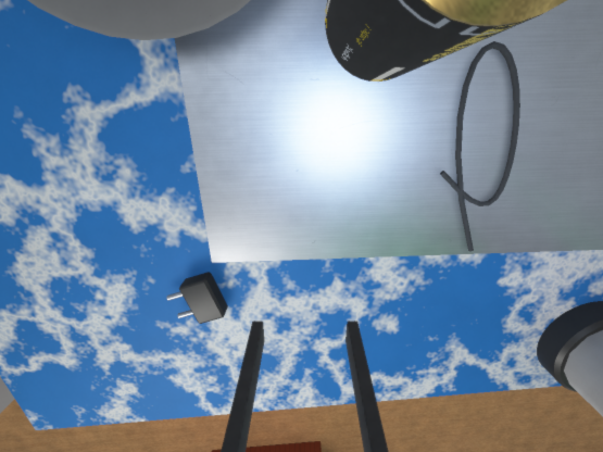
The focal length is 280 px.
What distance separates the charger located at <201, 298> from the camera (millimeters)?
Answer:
223mm
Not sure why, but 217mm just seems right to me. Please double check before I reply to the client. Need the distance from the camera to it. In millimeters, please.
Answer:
223mm
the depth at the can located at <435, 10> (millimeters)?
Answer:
69mm
